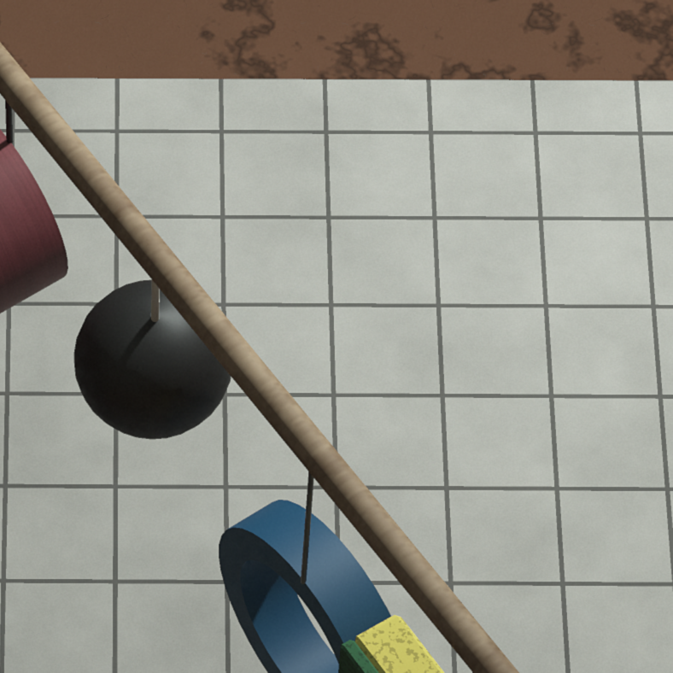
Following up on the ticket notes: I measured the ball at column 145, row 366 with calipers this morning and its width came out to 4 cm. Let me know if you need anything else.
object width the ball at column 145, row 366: 4 cm.
